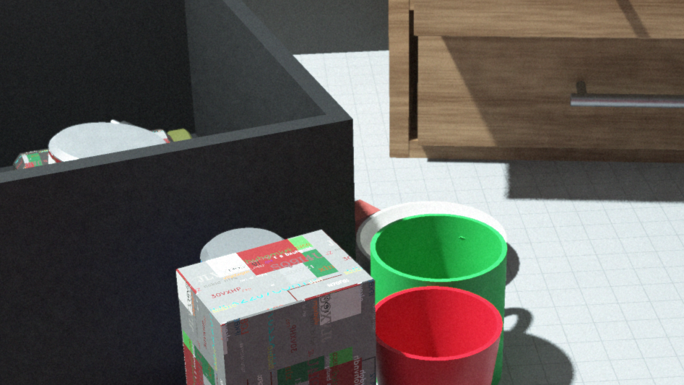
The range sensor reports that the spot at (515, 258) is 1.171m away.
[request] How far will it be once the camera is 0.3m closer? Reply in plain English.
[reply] Going by the figure you gave, it's 0.871m.
